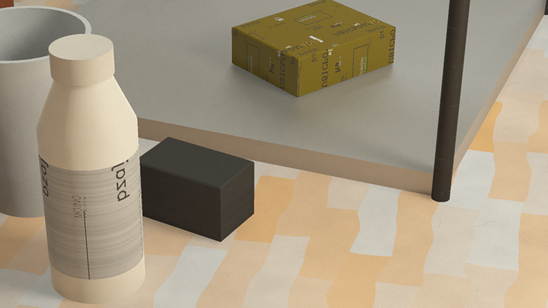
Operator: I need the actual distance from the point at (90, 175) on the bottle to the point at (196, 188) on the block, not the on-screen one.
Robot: ~9.1 cm.
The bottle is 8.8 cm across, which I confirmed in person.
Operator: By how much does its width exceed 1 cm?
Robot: 7.8 cm.
